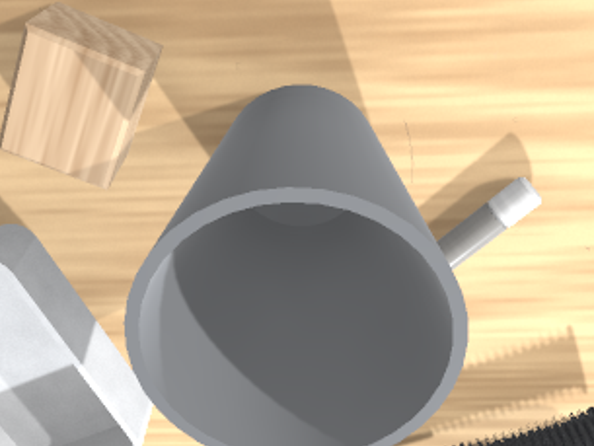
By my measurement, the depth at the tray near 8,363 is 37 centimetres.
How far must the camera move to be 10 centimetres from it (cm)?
27 centimetres
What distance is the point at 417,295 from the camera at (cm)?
23.8 centimetres
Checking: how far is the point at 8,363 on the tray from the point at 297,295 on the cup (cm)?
17.2 centimetres
